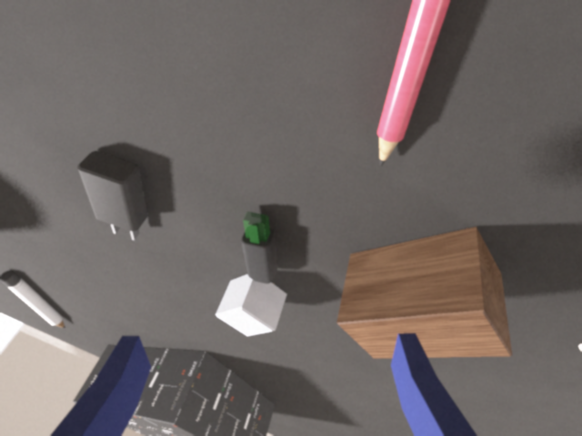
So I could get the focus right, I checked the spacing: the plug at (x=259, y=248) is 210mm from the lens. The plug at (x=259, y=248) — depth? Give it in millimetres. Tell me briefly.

It's 210 millimeters.

